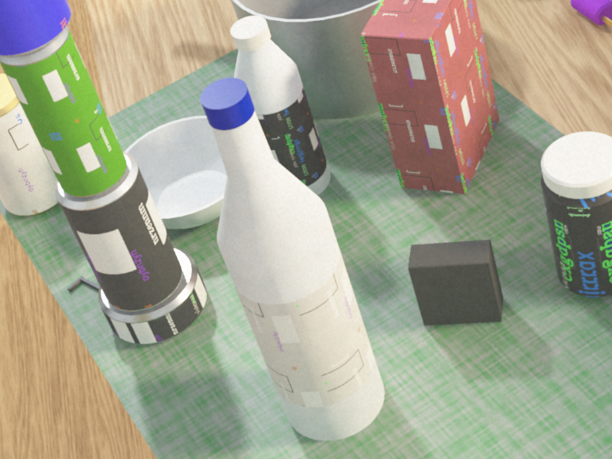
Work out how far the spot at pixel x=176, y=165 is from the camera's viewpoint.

51 inches

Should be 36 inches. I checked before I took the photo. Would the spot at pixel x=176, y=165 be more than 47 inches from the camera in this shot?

No

